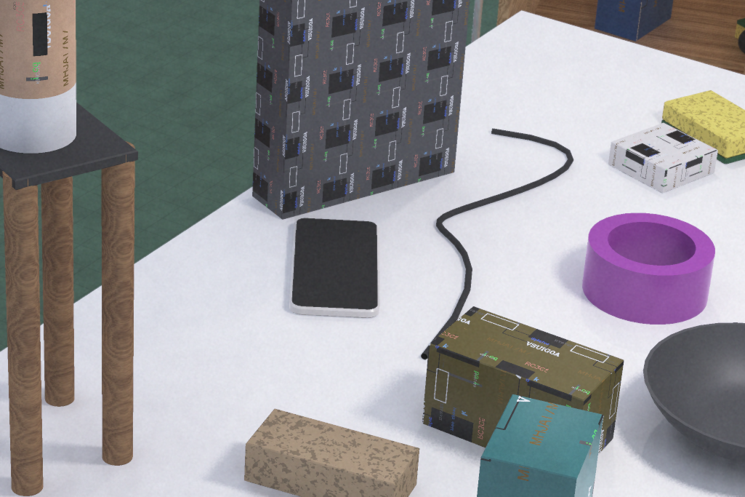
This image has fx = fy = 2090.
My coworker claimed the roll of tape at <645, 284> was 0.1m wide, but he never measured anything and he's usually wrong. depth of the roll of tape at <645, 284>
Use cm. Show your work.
True size ≈ 10.8 cm
Edge pixels: (585, 260), (711, 276)
Apparent size = √((711 − 585)² + (276 − 260)²) = 127 px
Depth = focal length × true size ÷ apparent size = 2090 × 10.8 ÷ 127 = 177.7 cm
